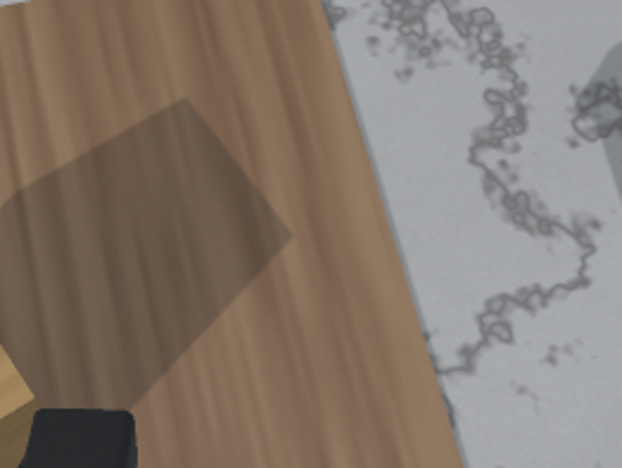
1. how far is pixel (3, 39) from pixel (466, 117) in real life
7.5cm
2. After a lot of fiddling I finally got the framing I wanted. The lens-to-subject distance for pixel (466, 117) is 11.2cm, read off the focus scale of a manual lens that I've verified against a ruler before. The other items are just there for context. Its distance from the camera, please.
11.2cm
